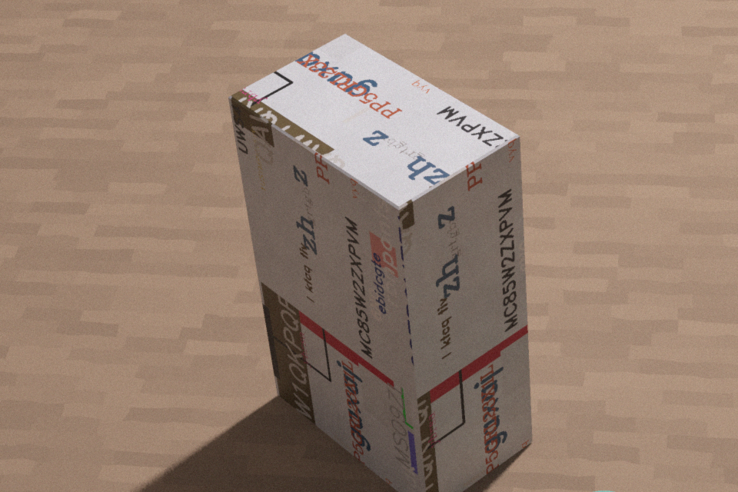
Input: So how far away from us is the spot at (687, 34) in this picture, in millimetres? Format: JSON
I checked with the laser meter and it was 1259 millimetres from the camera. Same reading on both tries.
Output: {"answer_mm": 1259}
